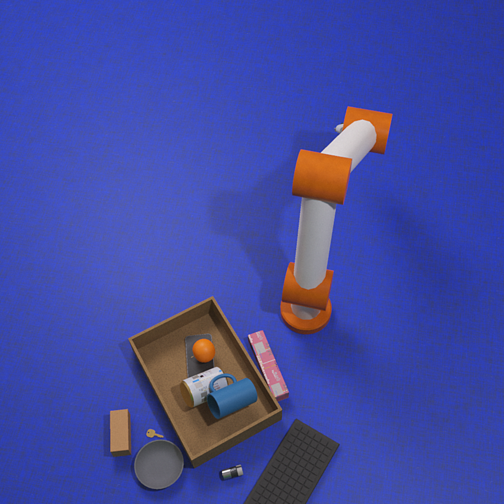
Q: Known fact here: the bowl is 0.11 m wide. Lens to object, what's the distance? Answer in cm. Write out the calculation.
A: Actual span = 11.0 cm (from the question)
Edges: (134, 464), (183, 464)
Span in the image = 183 − 134 = 49 px
Focal length ≈ 740 px
Depth = focal length × actual span / span in the image = 740 × 11.0 / 49 = 166.1 cm
